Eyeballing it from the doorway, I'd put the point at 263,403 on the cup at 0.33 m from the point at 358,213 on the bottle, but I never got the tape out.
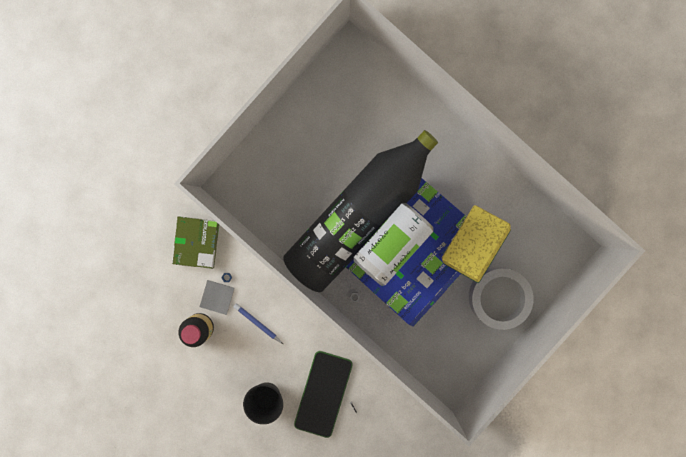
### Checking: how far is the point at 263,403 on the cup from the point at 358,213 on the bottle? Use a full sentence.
The segment joining the point at 263,403 on the cup and the point at 358,213 on the bottle has a length of 0.4 m.

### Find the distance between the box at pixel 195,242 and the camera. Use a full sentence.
Along the camera's viewing axis, the box at pixel 195,242 is 1.65 m out.

